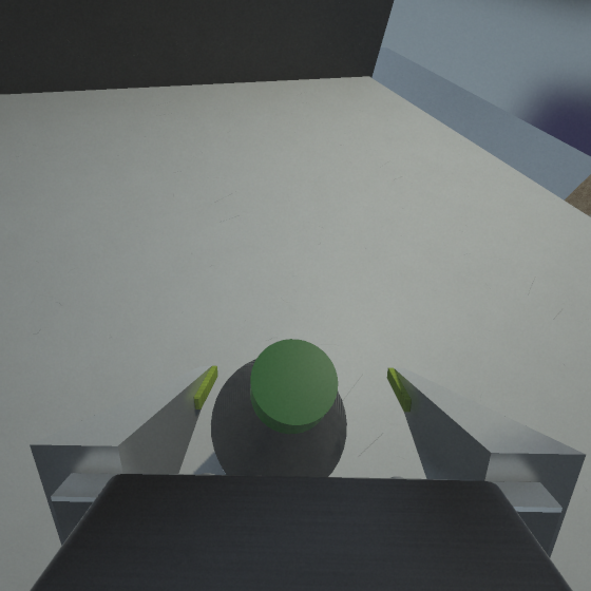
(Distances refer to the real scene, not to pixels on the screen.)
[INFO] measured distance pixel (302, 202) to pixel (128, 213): 24 cm
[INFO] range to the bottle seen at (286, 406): 9 cm
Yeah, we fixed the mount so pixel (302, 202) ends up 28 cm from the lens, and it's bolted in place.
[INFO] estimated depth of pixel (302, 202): 28 cm
